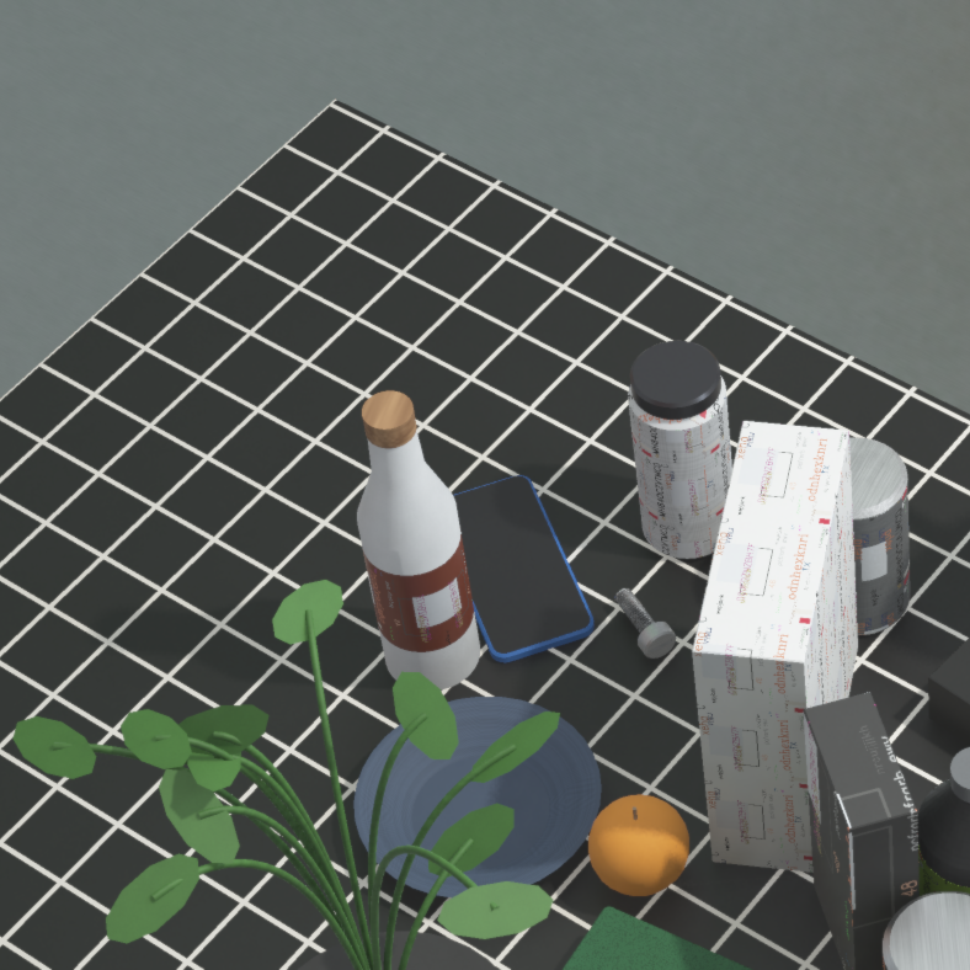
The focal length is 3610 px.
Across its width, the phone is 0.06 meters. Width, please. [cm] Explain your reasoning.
True size ≈ 6.0 cm (given)
Answer: 6.0 cm
